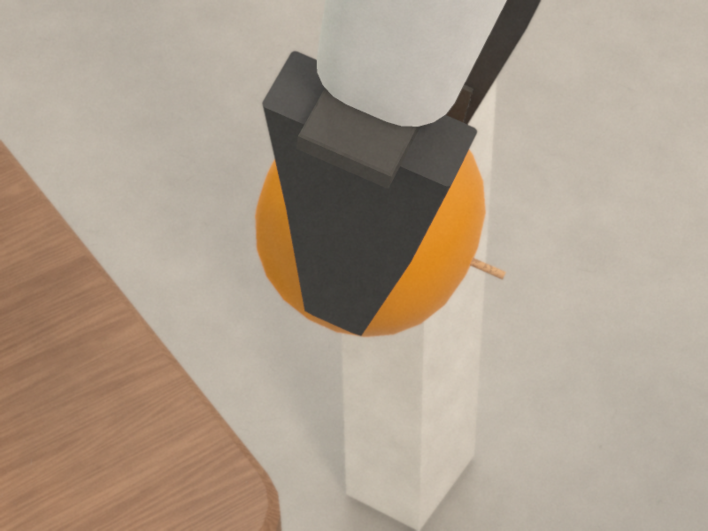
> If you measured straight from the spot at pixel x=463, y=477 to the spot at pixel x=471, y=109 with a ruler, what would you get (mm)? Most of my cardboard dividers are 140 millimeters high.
992 millimeters
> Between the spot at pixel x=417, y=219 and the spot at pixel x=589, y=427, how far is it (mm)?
1131 millimeters
